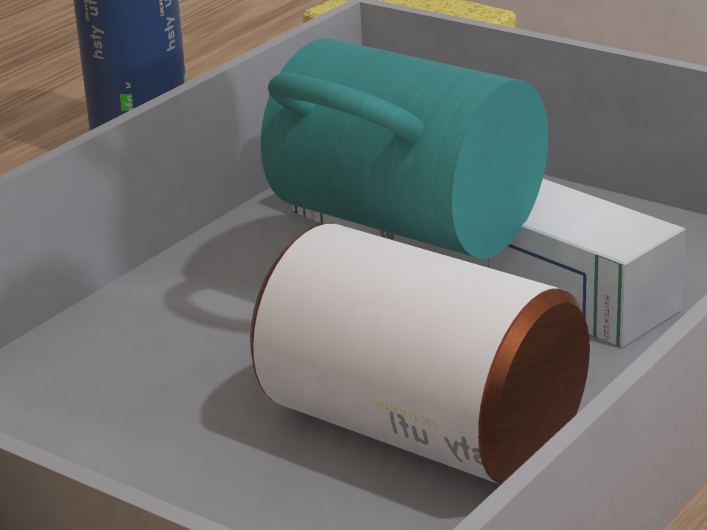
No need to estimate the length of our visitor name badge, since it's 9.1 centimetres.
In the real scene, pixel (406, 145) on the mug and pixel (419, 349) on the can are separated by 11.1 centimetres, point to point.
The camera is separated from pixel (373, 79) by 71.9 centimetres.
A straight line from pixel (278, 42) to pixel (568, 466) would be 37.4 centimetres long.
